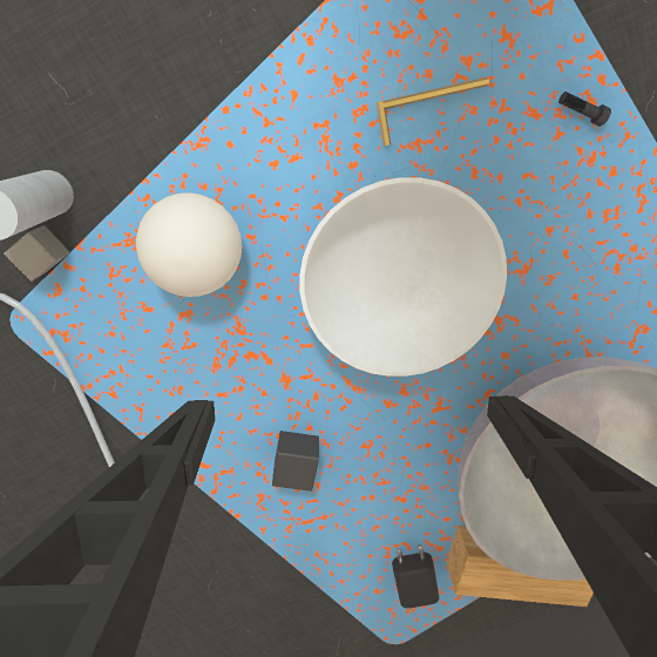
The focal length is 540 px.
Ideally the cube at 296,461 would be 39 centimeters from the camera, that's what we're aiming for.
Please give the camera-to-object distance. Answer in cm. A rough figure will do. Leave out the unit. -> 42
